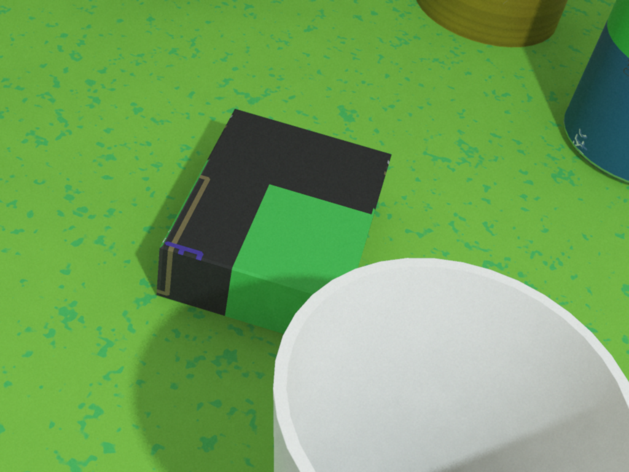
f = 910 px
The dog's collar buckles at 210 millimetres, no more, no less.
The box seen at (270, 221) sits 343 millimetres from the camera.
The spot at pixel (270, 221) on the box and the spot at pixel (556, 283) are 129 millimetres apart.
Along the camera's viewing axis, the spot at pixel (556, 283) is 385 millimetres out.
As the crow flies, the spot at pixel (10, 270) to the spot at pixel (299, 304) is 111 millimetres.
